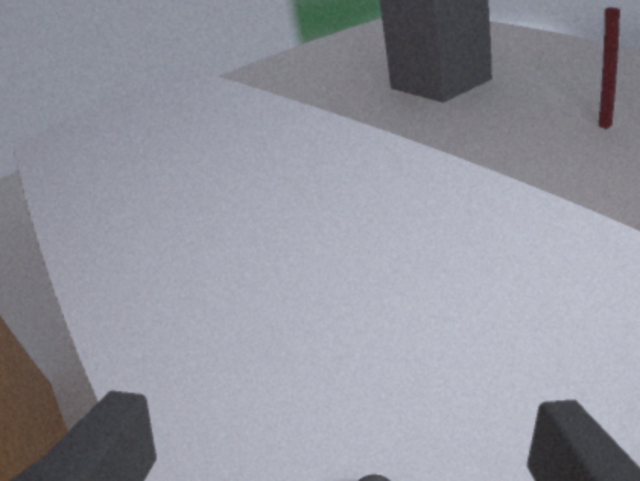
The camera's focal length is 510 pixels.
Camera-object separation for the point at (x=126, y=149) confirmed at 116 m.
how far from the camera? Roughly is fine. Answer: I think there's been a mix-up: it looks like 116 cm, not 116 m.
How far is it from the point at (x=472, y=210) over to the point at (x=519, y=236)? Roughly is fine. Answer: 9 cm
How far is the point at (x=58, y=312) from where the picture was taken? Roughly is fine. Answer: 222 cm
